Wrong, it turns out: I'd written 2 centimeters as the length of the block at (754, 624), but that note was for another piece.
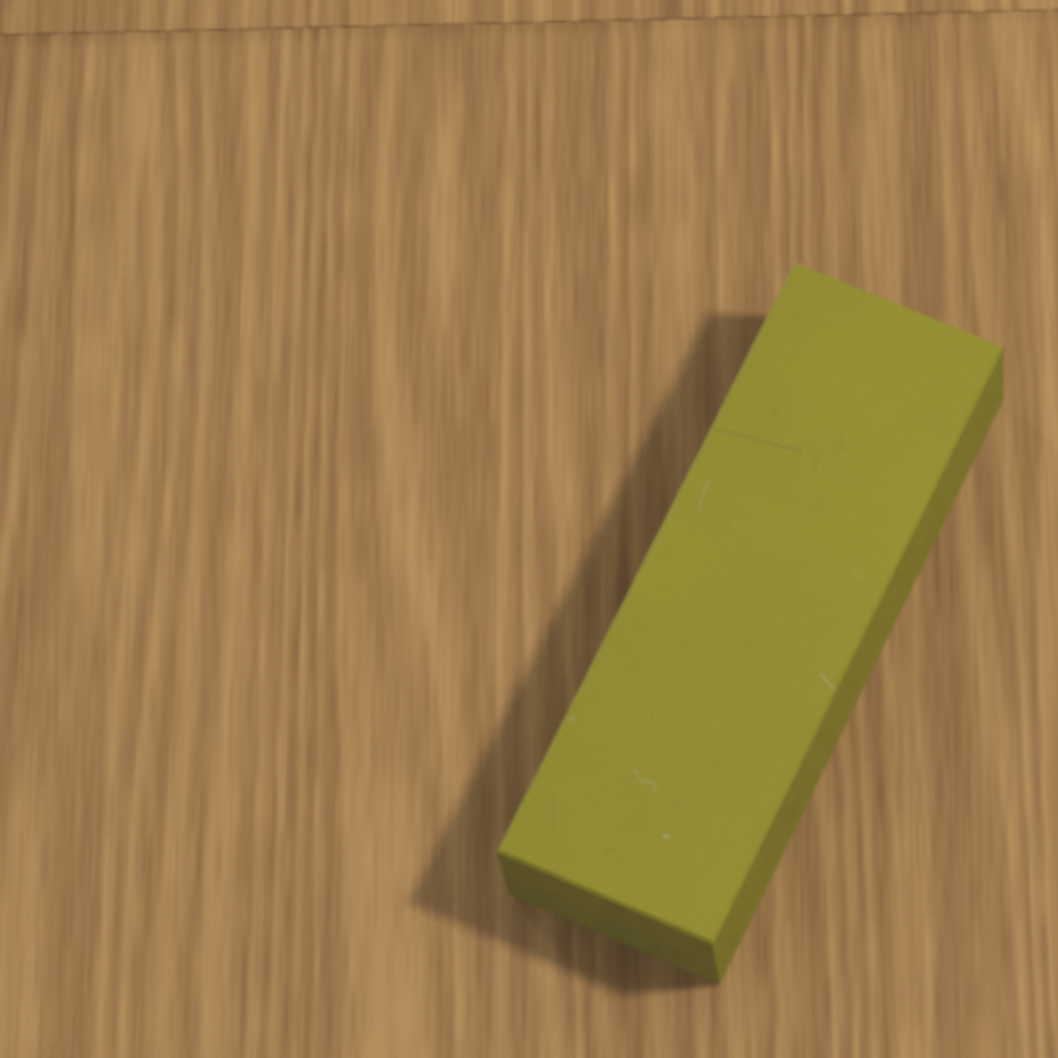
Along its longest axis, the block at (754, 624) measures 12 centimeters.
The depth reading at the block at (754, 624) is 89 centimeters.
